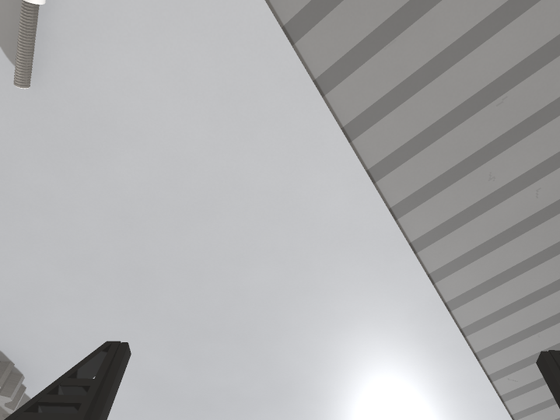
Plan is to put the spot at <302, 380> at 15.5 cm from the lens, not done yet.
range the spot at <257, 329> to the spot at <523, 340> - 13 cm
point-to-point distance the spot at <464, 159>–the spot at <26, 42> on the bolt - 15.5 cm
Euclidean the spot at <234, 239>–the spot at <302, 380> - 9.8 cm
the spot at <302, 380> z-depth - 24.6 cm
